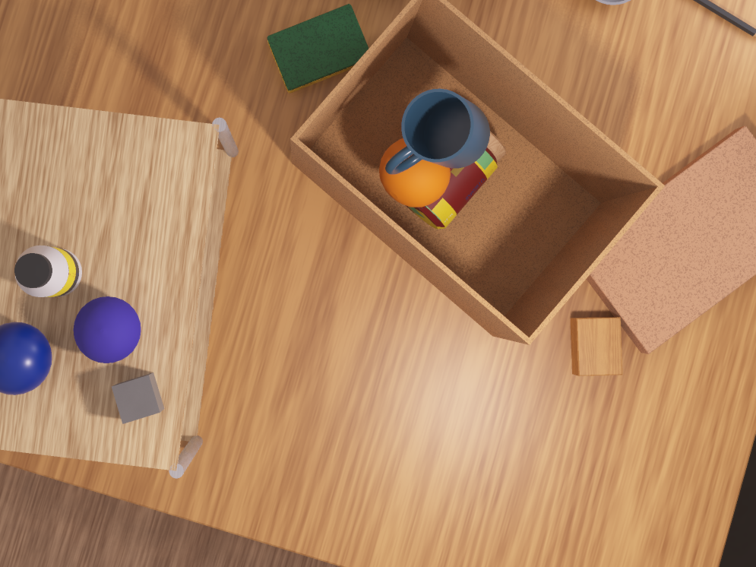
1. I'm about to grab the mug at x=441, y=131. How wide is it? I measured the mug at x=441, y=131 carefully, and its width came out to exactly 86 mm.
86 mm
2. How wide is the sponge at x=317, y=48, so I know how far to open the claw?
69 mm
